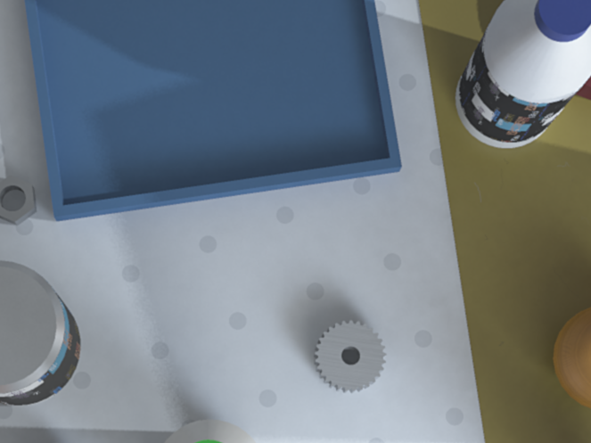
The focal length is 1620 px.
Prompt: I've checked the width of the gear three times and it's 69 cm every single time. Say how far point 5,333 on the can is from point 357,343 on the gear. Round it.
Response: about 22 cm

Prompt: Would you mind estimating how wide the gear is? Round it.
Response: I think there's been a mix-up: it looks like 4 cm, not 69 cm.

